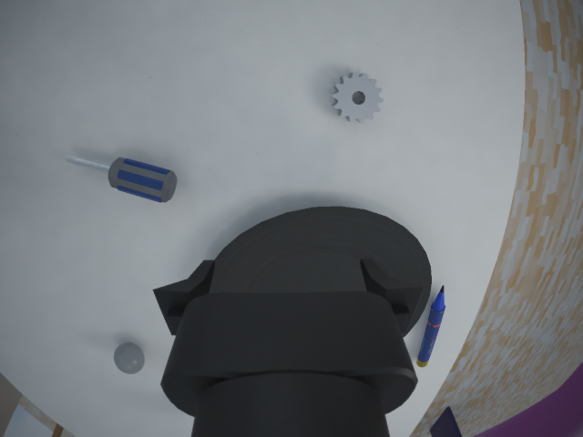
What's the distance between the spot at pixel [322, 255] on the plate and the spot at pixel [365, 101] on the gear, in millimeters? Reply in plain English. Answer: The segment joining the spot at pixel [322, 255] on the plate and the spot at pixel [365, 101] on the gear has a length of 125 millimetres.
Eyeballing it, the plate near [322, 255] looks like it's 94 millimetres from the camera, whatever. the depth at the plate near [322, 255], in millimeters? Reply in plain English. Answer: The scene depth at the plate near [322, 255] is 230 millimetres.
